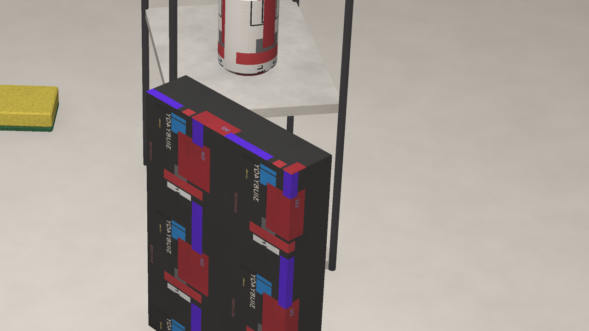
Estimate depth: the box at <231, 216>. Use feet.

5 feet

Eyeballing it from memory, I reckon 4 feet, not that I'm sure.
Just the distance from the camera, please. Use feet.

5 feet

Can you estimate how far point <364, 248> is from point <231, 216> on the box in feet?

1 foot

